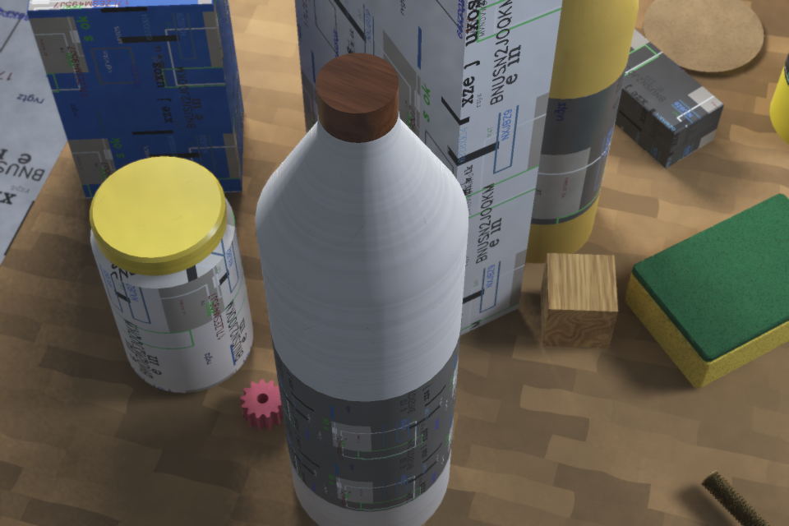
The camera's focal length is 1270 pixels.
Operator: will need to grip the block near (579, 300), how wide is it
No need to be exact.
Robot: 2 inches
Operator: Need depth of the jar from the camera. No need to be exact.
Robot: 25 inches
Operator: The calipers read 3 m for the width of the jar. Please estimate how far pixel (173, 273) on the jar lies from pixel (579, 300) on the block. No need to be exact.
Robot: 9 inches
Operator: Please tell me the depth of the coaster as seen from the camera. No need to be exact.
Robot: 36 inches
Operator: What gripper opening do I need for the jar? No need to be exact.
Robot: It looks closer to 3 inches, so I'd double-check that 3 m.
